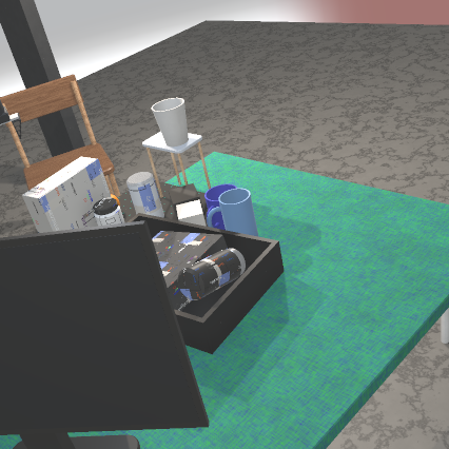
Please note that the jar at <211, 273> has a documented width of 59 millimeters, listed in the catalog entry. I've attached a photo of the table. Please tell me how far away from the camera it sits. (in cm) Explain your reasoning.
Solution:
Actual size ≈ 5.9 cm (your figure)
Endpoints: (204, 259), (218, 287)
Size in pixels = √((218 - 204)² + (287 - 259)²) = 31 px
Focal length ≈ 610 px
Depth = focal length × actual size / size in pixels = 610 × 5.9 / 31 = 116.1 cm
